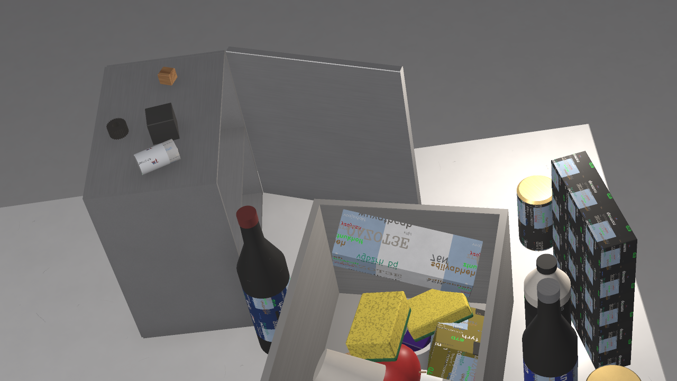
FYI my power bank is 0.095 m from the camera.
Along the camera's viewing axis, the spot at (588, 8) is 3.8 m out.
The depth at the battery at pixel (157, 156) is 1.8 m.
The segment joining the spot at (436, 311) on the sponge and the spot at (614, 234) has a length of 0.3 m.
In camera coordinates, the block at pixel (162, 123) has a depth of 1.8 m.
